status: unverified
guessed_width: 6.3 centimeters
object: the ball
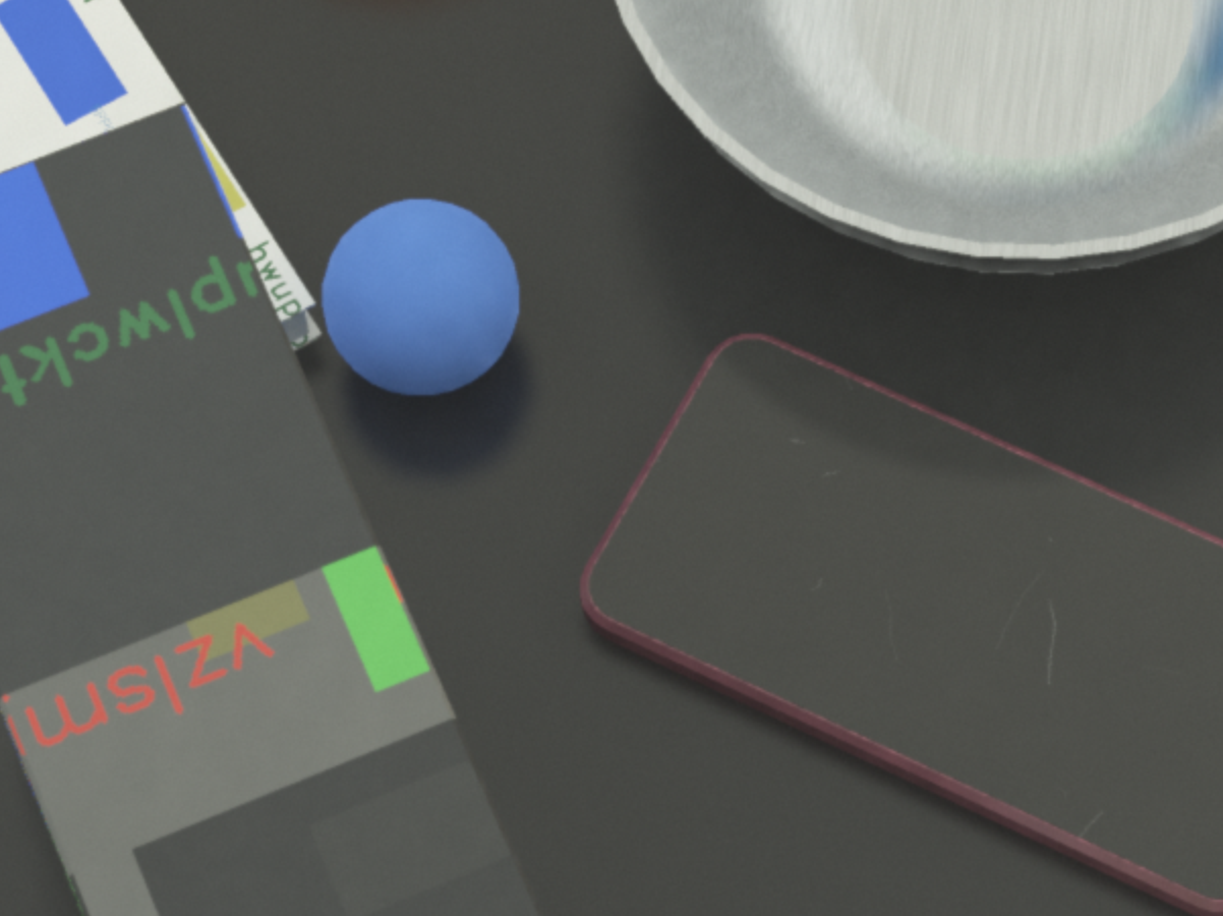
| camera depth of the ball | 105.8 centimeters |
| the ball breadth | 3.9 centimeters |
